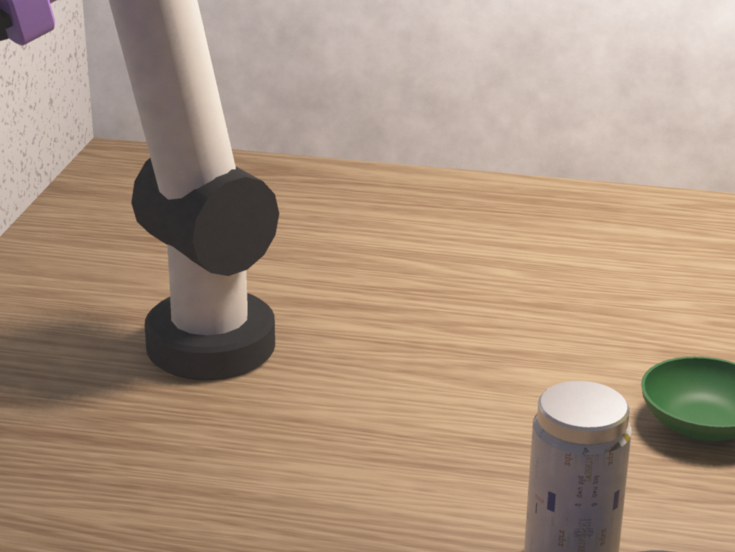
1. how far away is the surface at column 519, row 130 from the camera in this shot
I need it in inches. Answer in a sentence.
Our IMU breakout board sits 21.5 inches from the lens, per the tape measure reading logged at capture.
The camera is 69.8 inches from the surface at column 519, row 130.
